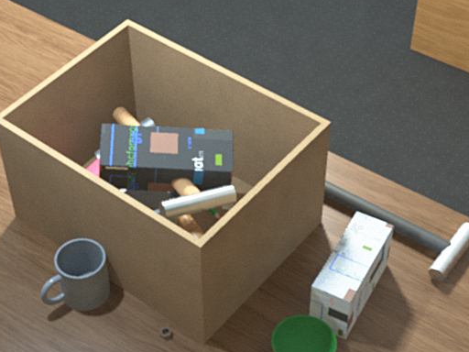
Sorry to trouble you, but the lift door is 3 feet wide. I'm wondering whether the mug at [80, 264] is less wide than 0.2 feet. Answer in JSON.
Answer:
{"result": false}
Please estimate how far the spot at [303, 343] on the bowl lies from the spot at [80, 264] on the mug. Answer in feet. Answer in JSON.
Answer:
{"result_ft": 1.2}
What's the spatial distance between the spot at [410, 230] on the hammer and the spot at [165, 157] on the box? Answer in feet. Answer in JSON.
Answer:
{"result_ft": 1.4}
